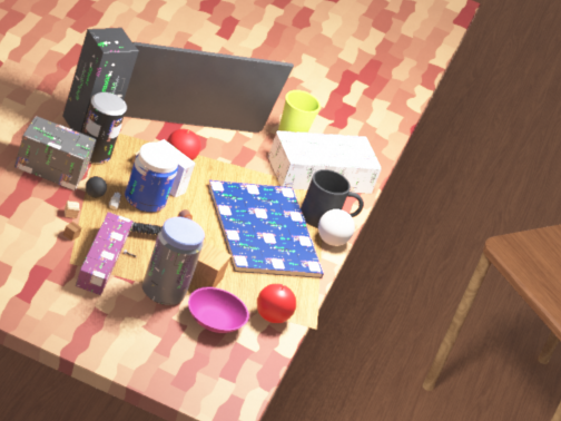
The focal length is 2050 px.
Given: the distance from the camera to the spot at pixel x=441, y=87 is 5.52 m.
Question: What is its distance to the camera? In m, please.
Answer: 5.52 m

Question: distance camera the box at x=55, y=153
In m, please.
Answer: 3.32 m

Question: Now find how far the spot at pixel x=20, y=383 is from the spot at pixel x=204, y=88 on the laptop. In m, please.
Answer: 0.92 m

